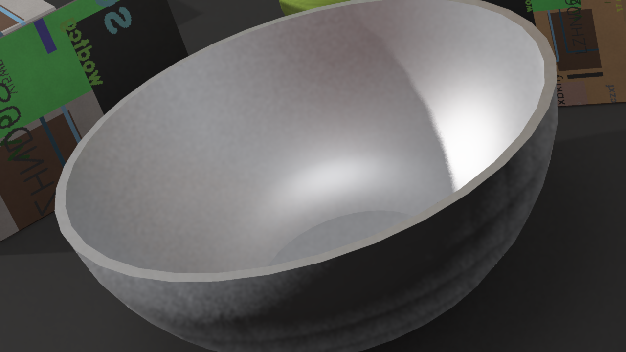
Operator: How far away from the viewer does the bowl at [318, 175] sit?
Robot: 35.4 cm.
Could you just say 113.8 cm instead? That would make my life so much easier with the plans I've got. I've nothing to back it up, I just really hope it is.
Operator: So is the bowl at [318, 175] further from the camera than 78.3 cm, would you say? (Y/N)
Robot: N.
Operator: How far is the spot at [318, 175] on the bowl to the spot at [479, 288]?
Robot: 7.5 cm.
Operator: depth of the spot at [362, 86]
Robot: 35.4 cm.
